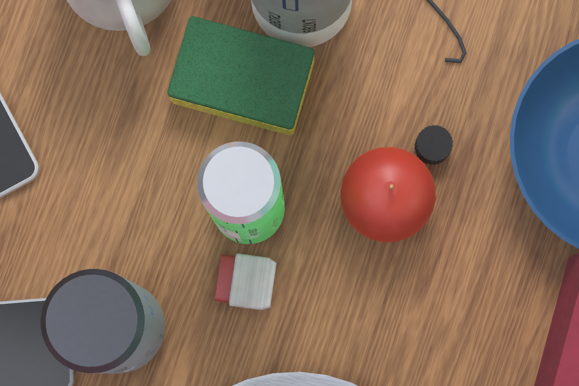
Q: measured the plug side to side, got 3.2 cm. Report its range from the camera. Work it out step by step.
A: Real span = 3.2 cm, as given
Edge pixels: (217, 277), (273, 285)
Span in the image = sqrt((273 - 217)^2 + (285 - 277)^2) = 57 px
Focal length: about 1280 px
Depth = focal length * real span / span in the image = 1280 * 3.2 / 57 = 71.9 cm
